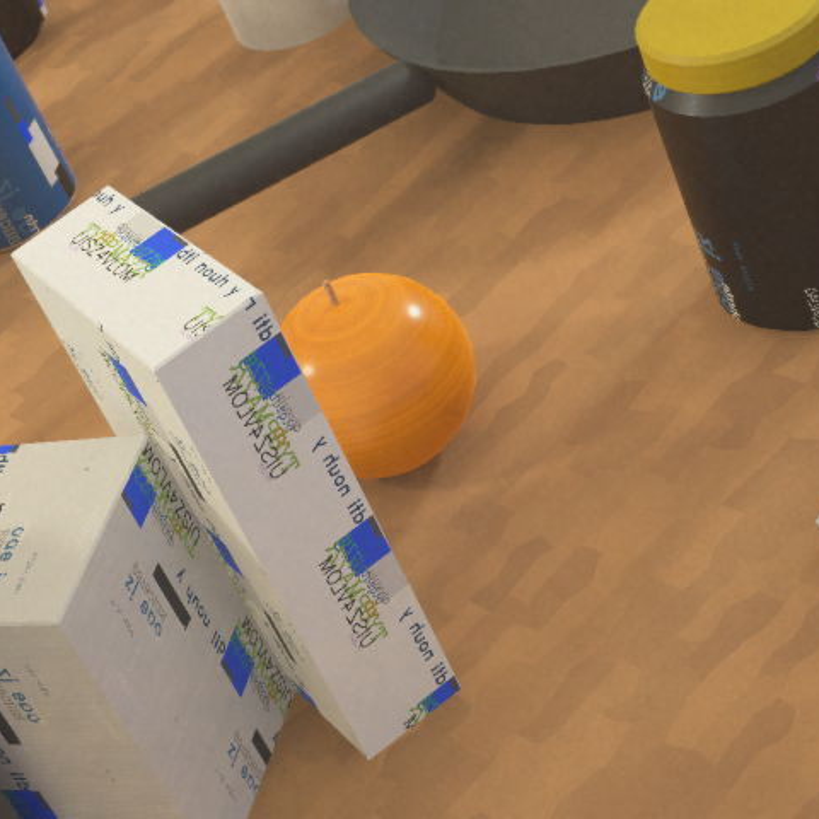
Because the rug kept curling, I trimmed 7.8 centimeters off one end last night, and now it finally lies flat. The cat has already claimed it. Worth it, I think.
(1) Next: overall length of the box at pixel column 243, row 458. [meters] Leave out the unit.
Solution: 0.192
